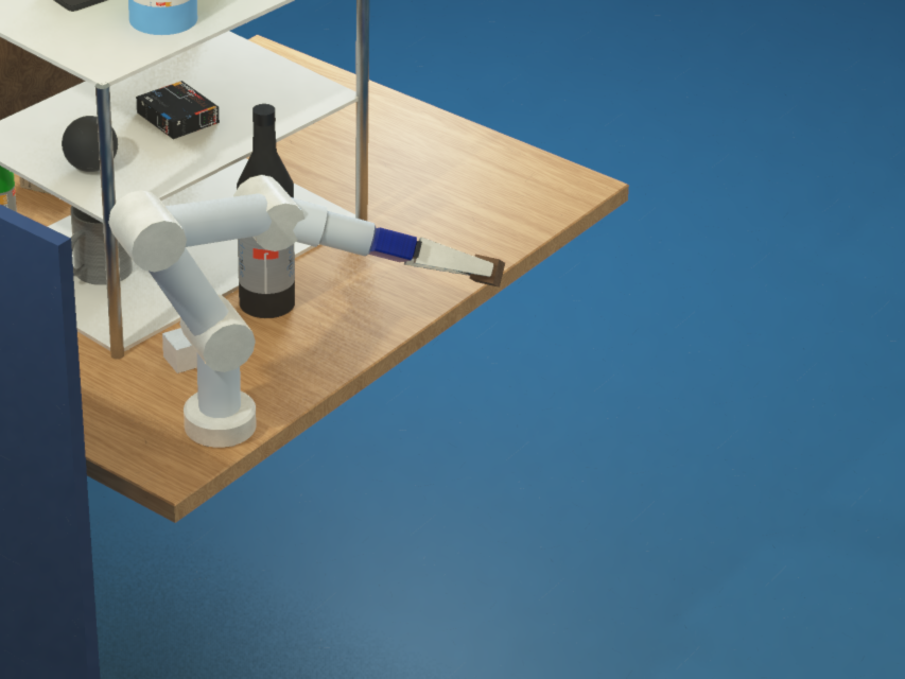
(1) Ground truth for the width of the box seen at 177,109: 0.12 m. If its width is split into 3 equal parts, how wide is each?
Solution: It works out to 0.04 m.
